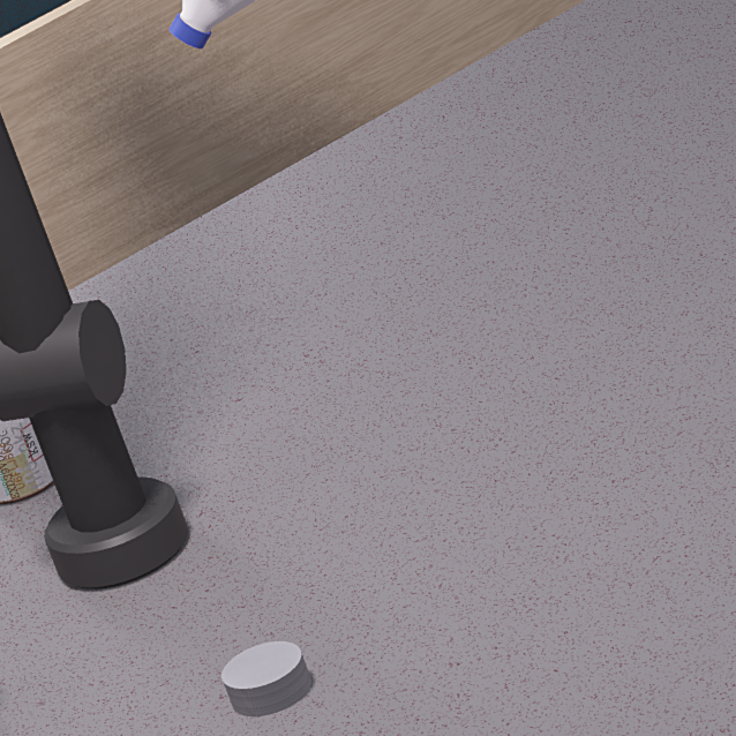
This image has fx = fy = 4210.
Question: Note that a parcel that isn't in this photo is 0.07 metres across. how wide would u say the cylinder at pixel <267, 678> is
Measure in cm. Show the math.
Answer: Distance ≈ 258.5 cm
Endpoints: (227, 693), (305, 664)
Span in the image = √((305 − 227)² + (693 − 664)²) = 83 px
True span = distance × span in the image / focal length = 258.5 × 83 / 4210 = 5.1 cm
